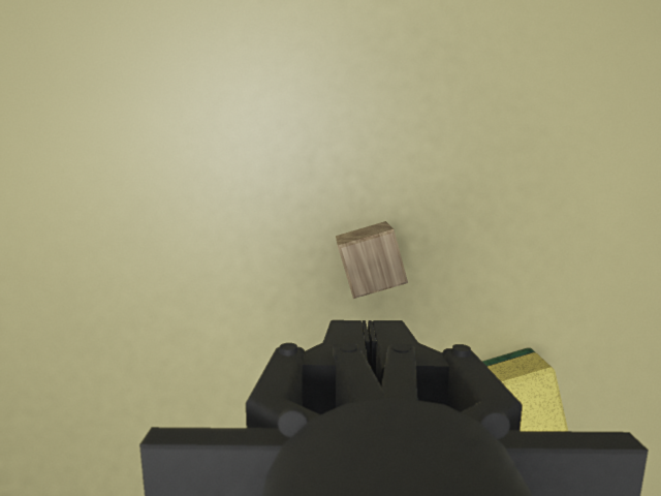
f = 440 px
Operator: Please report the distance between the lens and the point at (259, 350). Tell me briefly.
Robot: Looks like 251 millimeters.
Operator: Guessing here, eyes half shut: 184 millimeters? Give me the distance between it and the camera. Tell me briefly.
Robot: 251 millimeters or so.
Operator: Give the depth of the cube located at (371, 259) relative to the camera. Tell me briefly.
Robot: Maybe 212 millimeters.
